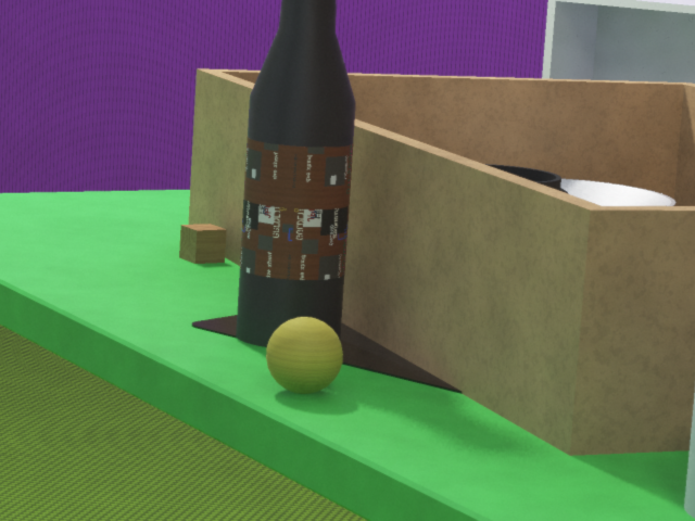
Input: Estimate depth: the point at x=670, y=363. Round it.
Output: about 1.13 m
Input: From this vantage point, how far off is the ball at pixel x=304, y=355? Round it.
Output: about 1.19 m
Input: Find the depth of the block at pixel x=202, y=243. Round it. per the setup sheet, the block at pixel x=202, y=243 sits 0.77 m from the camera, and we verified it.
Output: 0.77 m
